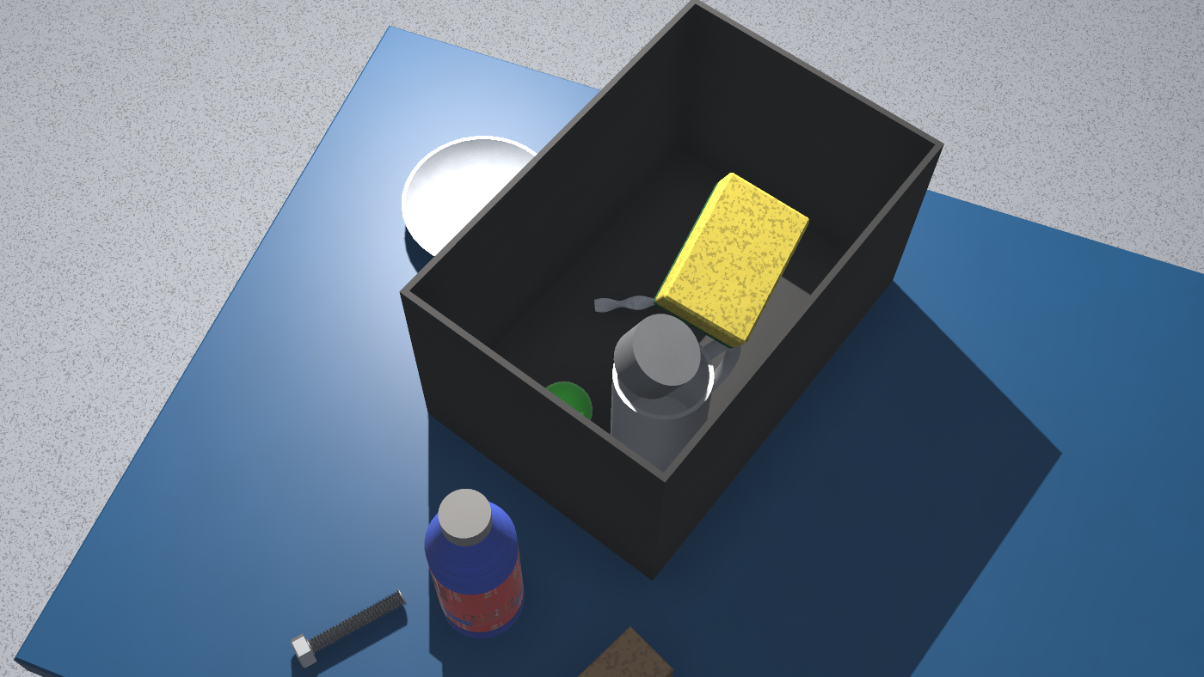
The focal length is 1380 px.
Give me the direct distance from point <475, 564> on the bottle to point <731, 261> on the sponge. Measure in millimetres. 255
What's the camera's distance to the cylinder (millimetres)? 860
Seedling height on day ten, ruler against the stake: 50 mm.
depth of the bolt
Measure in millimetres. 888
